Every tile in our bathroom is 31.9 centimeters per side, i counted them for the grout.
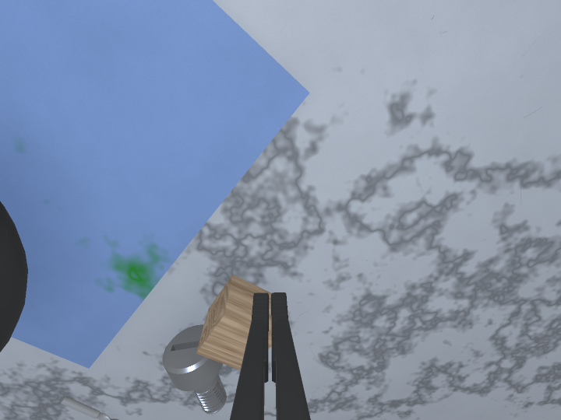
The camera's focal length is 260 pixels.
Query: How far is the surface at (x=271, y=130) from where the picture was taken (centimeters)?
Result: 14.3
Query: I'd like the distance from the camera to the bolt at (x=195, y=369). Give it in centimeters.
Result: 16.7
